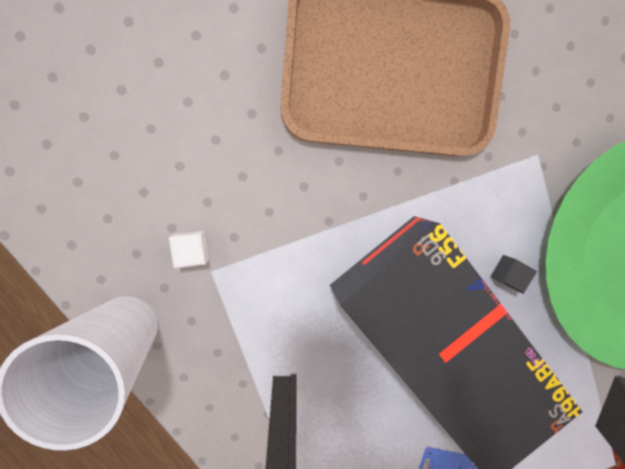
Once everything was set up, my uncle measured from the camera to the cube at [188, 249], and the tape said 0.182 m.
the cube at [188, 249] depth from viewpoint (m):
0.182
